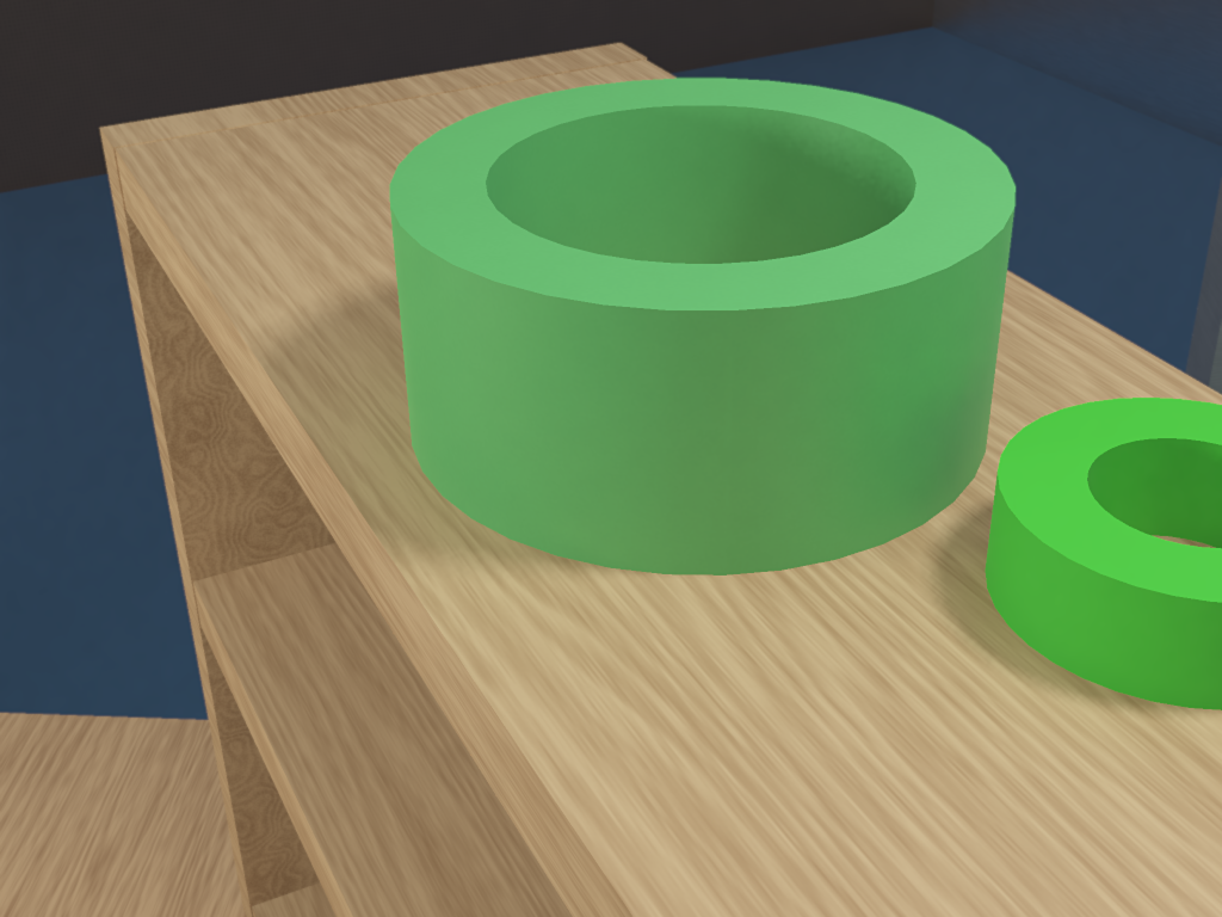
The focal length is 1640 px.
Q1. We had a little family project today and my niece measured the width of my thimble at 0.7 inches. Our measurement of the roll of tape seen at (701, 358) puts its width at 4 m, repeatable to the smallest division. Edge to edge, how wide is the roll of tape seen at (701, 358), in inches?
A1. 4 m can't be right. It looks like about 4 inches.

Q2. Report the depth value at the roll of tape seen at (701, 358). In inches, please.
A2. Approximately 9.8 inches.

